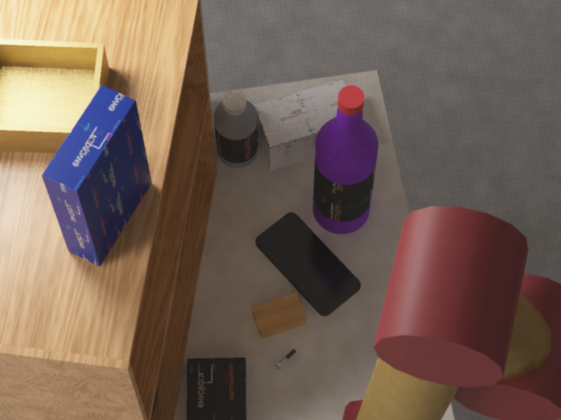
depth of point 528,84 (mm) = 2892
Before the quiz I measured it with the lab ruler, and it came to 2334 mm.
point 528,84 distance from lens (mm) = 2334
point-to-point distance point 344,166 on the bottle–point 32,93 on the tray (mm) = 331
